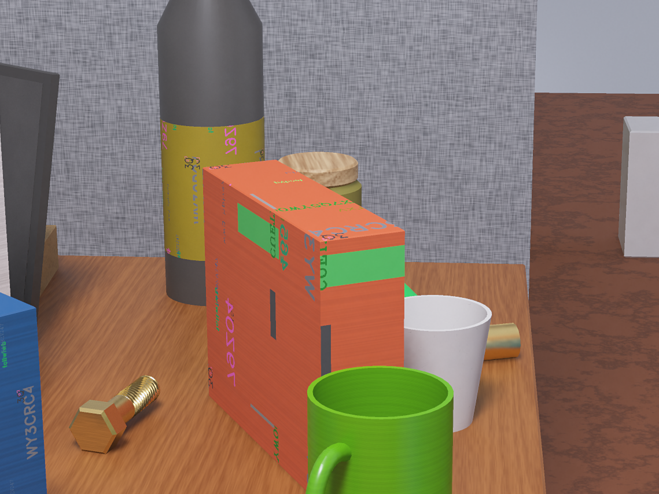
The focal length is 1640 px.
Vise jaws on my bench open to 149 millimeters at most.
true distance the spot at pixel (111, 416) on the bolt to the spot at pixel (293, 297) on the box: 164 millimeters
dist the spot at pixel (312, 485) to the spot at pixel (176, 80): 572 millimeters
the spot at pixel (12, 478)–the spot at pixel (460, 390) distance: 354 millimeters
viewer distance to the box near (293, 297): 1014 millimeters
